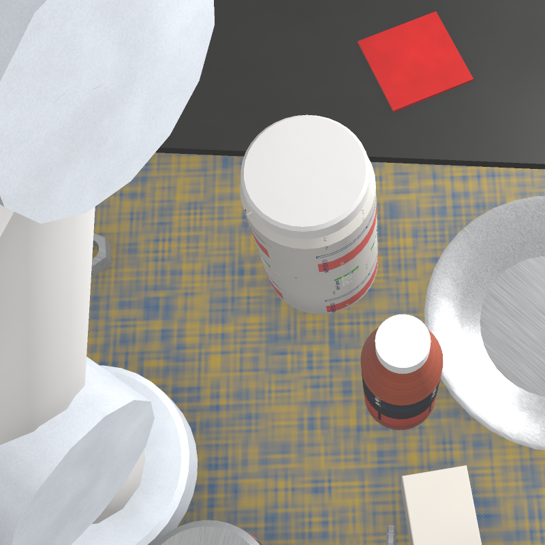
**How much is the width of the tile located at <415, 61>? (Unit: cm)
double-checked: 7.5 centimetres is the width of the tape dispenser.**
I'd say 6.5 centimetres.

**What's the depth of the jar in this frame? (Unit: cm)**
The camera is 51 centimetres from the jar.

